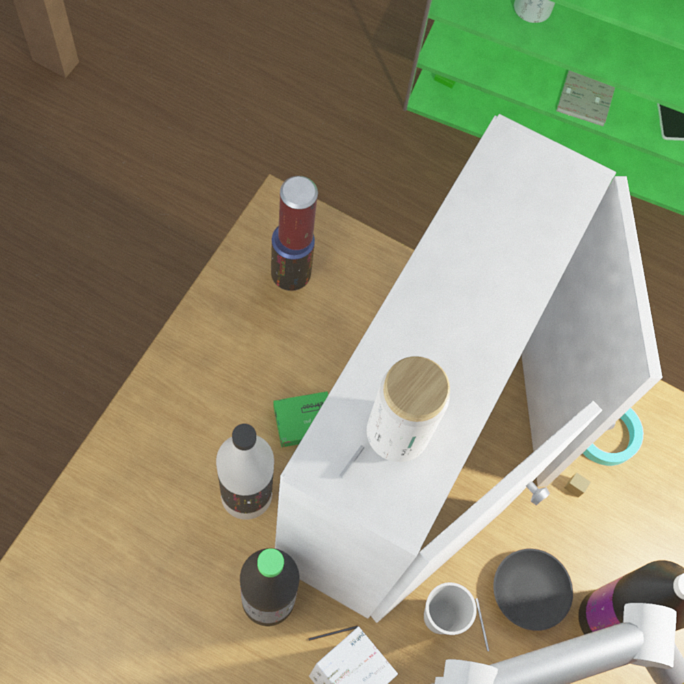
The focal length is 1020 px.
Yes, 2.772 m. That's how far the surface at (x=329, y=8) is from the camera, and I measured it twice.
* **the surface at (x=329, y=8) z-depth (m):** 2.772
